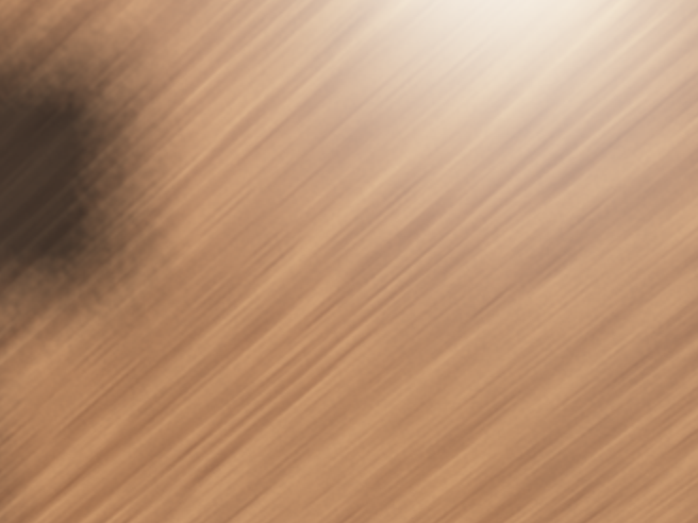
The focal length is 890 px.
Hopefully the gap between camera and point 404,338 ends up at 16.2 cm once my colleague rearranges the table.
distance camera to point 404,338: 13 cm
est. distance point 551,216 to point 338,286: 3.1 cm
